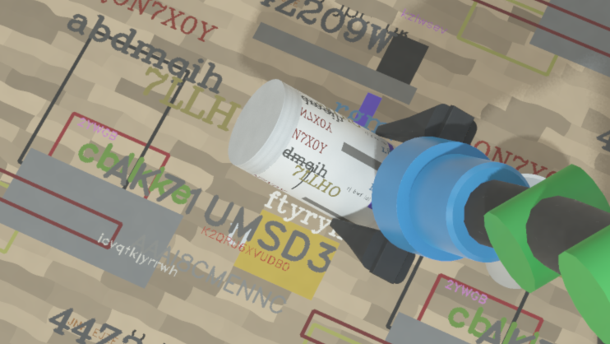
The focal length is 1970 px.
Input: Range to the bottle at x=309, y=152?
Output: 136.5 cm
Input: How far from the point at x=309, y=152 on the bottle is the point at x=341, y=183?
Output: 3.5 cm
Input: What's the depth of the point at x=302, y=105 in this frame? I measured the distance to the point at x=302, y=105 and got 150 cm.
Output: 150 cm
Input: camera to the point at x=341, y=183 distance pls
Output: 151.3 cm
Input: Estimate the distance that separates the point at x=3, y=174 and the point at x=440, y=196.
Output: 57.6 cm
